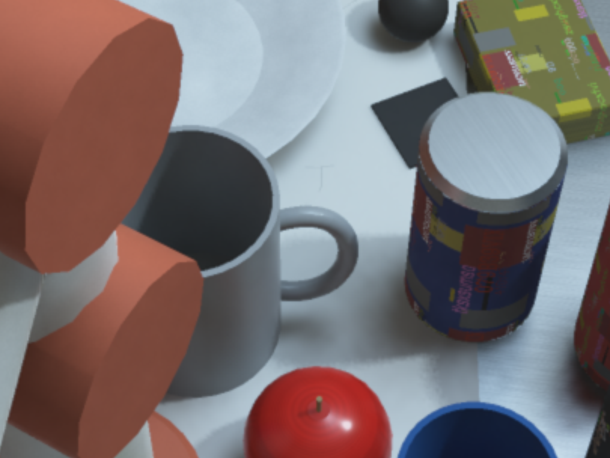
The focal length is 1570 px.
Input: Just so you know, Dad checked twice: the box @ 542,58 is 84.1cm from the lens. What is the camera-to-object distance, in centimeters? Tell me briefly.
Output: From what you told me, 84.1cm.
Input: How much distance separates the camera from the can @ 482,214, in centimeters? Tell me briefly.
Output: 68.1cm from the camera.
